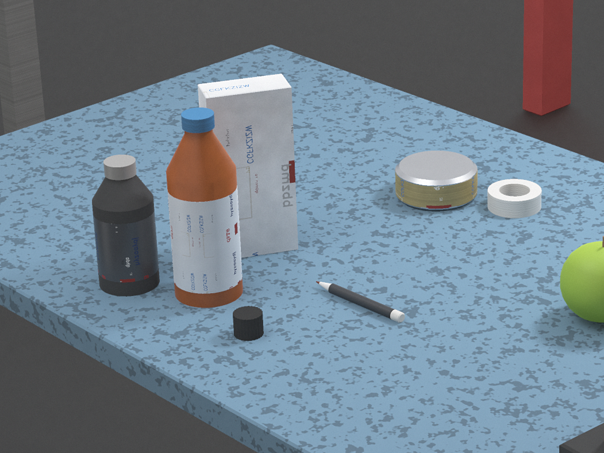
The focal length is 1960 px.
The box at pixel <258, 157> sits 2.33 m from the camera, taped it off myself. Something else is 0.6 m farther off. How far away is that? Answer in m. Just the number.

2.93

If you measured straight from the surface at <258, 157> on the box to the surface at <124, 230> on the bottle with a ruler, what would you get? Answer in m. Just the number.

0.19

